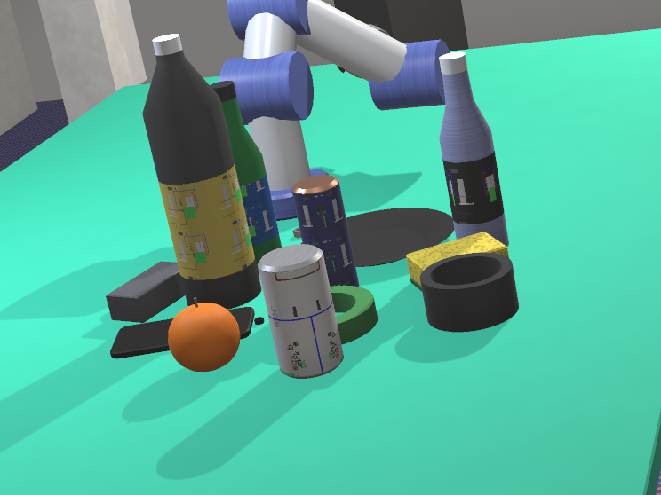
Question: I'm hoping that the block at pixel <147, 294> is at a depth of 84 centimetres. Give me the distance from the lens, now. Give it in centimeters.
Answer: 178 centimetres

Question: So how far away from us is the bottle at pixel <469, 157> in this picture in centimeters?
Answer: 173 centimetres

